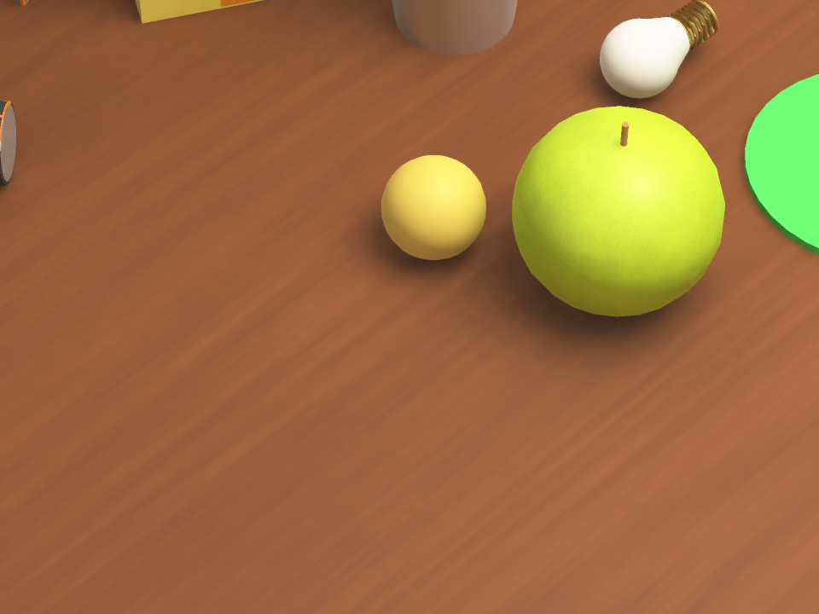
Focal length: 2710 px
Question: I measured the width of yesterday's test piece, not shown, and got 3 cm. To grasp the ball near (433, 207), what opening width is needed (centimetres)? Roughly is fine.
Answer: 4

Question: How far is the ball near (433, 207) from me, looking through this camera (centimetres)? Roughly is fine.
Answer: 101

